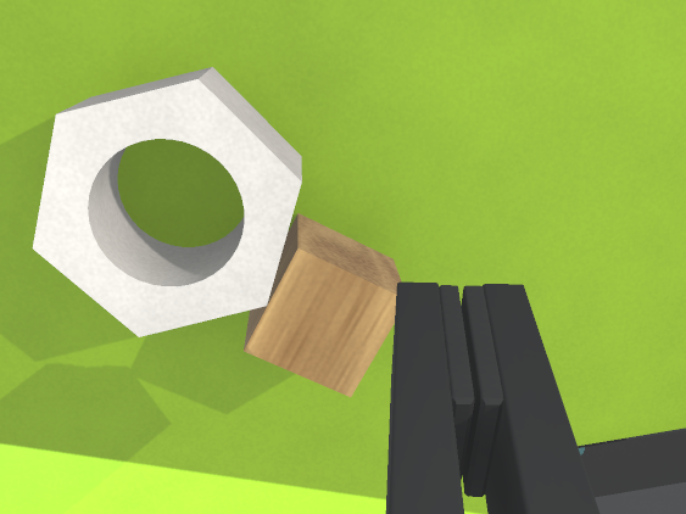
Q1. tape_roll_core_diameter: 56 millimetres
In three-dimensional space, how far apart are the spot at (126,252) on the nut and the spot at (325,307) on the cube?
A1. 36 millimetres

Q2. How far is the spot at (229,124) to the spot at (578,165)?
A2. 68 millimetres

